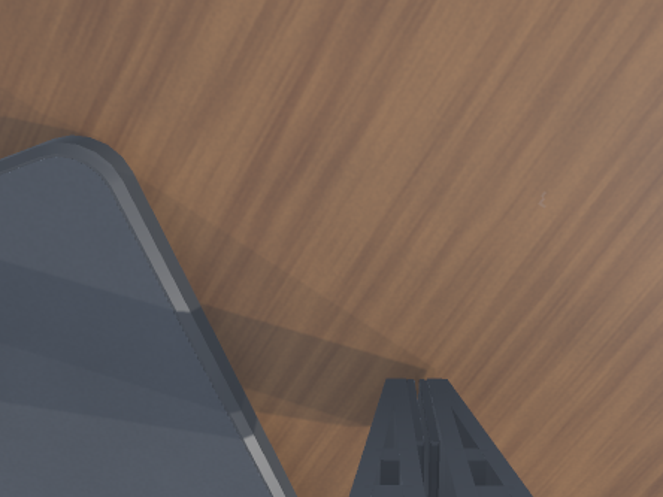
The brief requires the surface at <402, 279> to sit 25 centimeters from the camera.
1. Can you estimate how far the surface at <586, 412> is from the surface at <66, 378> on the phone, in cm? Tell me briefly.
About 10 centimeters apart.
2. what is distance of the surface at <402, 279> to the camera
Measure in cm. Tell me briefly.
Its depth is about 11.5 centimeters.
